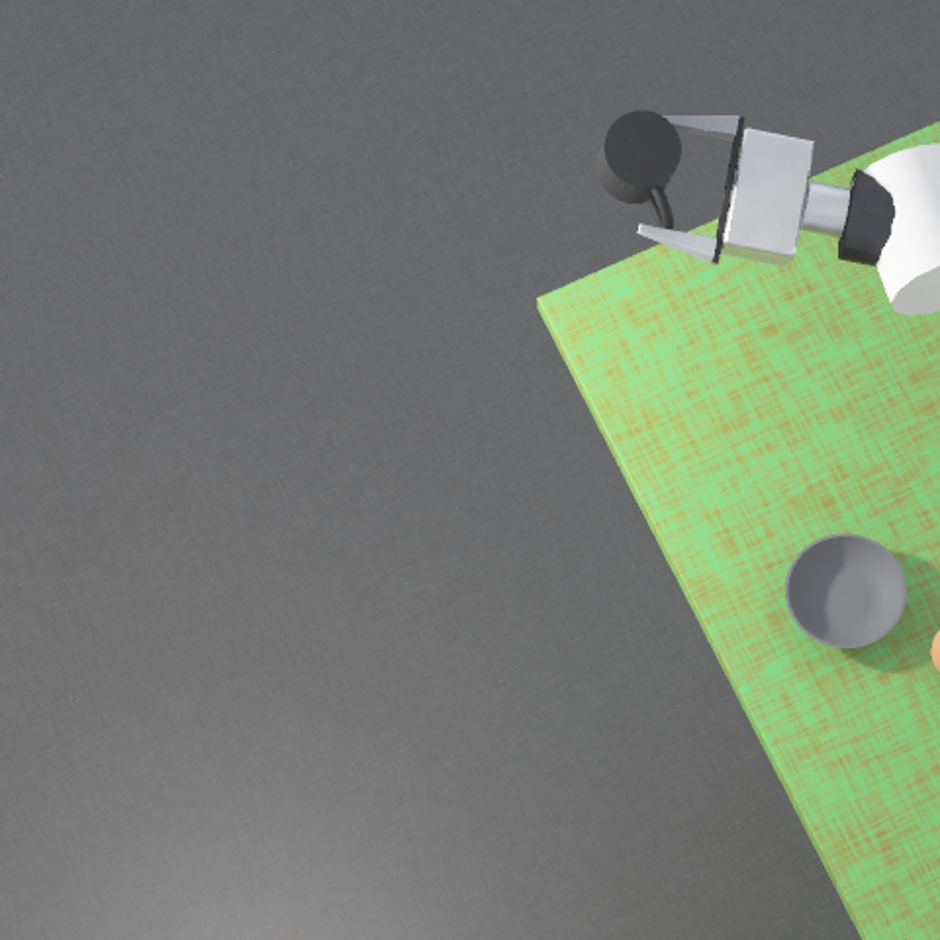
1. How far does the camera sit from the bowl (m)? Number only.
4.15
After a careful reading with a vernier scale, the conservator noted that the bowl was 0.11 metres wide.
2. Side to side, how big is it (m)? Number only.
0.11
